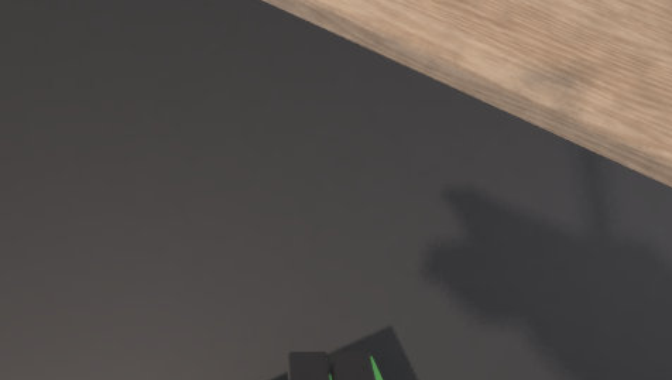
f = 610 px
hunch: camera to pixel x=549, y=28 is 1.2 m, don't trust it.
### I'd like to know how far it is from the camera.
1.495 m

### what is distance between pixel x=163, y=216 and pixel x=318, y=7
1.107 m

